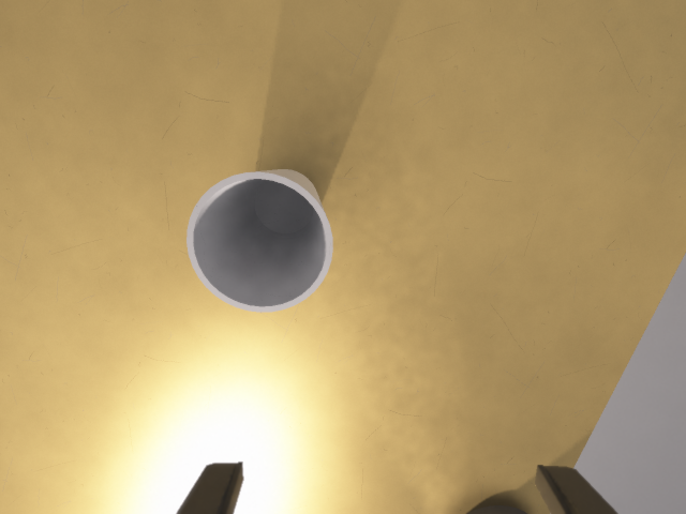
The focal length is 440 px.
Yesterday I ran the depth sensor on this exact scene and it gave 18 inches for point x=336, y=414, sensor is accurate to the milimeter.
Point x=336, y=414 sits 18 inches from the camera.
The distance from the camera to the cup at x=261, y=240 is 14.3 inches.
